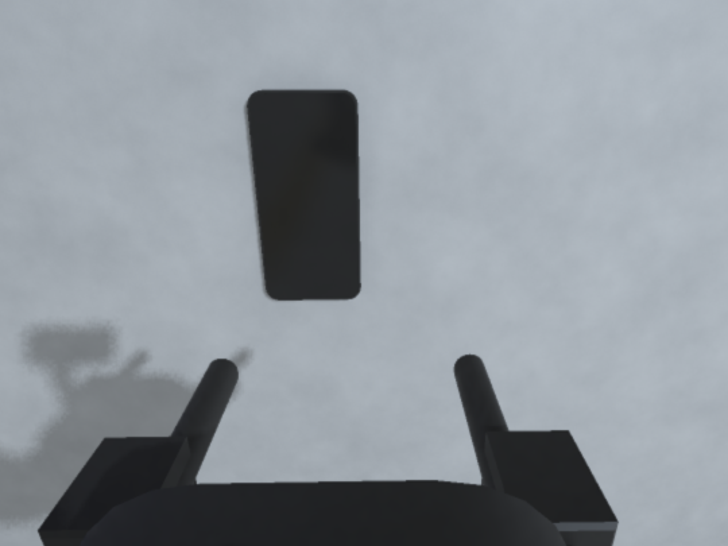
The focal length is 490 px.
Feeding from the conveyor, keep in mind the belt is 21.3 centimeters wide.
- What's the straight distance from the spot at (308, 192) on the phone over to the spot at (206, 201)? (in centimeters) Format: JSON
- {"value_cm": 7.8}
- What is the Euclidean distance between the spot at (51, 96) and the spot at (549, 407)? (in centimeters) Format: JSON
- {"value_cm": 47.2}
